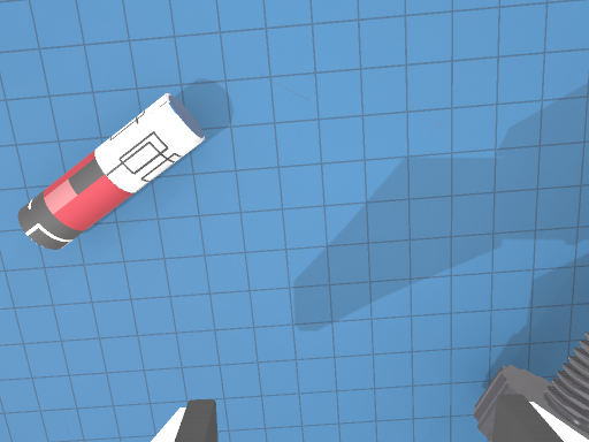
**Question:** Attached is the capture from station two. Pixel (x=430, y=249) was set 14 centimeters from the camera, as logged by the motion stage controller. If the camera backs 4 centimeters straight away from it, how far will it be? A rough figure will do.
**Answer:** 18 centimeters

